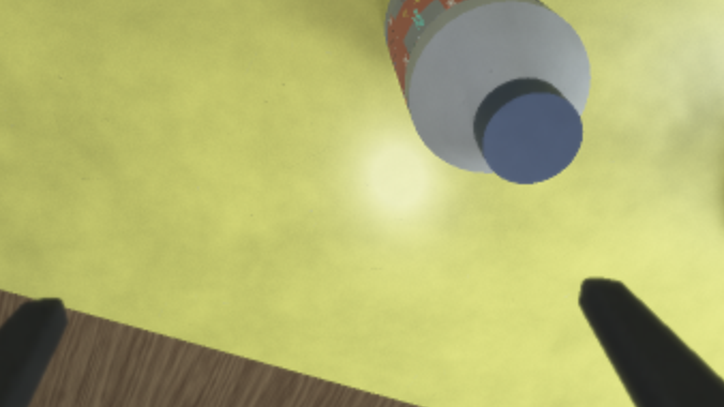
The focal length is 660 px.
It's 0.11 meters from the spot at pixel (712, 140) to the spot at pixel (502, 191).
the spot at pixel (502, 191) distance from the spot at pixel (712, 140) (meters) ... 0.11
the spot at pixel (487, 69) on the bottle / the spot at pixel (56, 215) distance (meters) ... 0.25
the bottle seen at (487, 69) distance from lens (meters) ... 0.205
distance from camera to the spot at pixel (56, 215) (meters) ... 0.344
